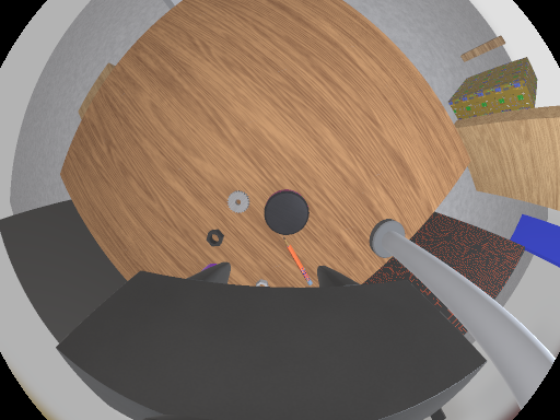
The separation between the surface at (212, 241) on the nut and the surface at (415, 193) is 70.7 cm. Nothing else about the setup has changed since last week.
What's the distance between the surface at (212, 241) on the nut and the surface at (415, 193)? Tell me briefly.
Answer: 70.7 cm
